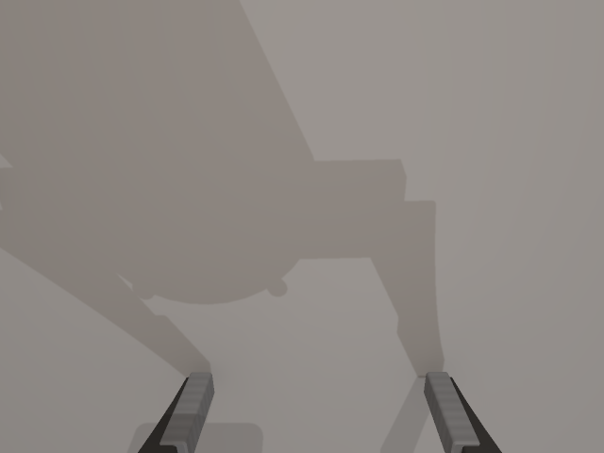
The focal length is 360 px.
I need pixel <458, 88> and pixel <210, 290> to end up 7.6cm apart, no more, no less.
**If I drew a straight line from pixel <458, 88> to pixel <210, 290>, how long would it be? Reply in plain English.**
roughly 8.3cm

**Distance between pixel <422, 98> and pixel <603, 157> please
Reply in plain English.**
~4.9cm

